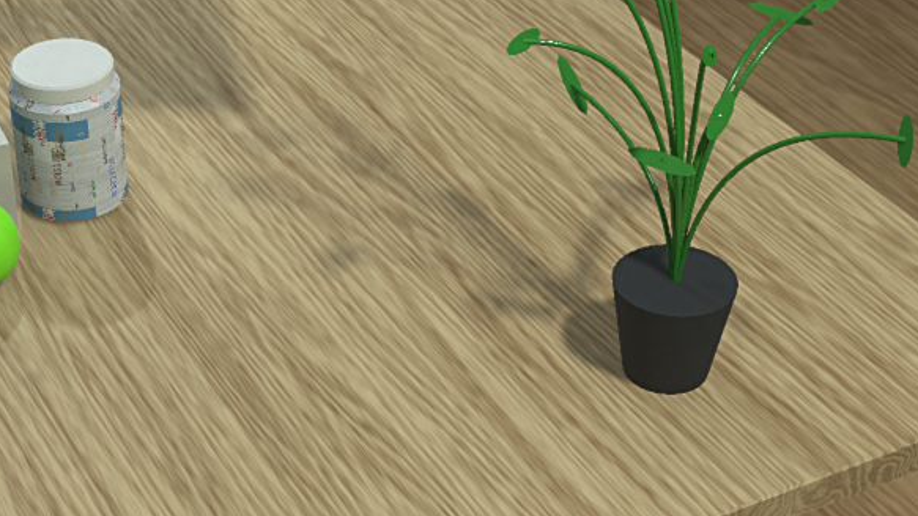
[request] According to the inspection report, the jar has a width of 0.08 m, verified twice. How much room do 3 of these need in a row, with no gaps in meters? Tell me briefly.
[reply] That comes to 0.24 m.
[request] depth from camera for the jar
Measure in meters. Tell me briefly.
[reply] 1.5 m.
